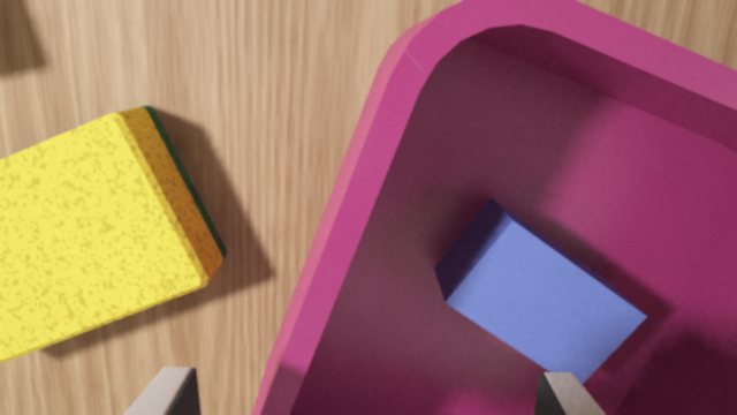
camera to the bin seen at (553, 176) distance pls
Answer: I'd say 201 mm.
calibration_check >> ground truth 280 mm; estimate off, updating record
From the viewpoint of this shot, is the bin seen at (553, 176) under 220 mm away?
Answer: No
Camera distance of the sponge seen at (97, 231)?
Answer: The depth is 246 mm.
